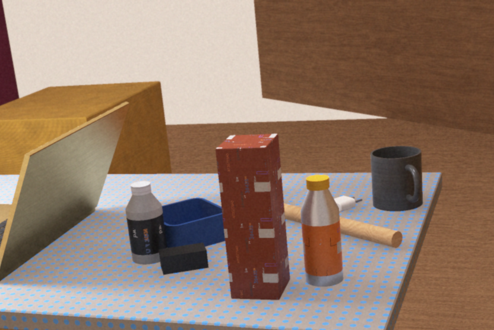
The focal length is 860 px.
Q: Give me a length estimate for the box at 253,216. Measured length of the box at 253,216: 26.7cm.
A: 26.7cm.
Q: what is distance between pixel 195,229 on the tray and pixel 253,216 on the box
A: Around 30.7cm.
